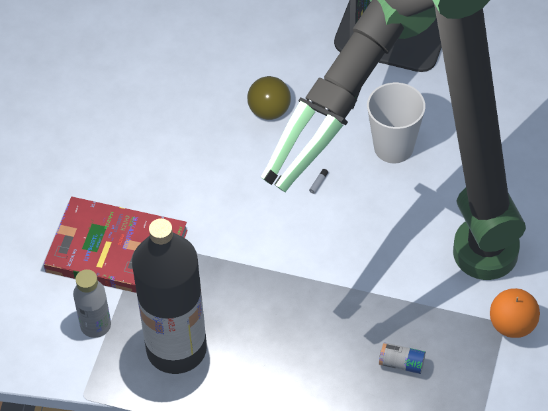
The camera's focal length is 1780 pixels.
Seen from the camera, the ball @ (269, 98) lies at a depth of 2.76 m.
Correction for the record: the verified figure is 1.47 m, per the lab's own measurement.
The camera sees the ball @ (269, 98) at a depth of 1.47 m.
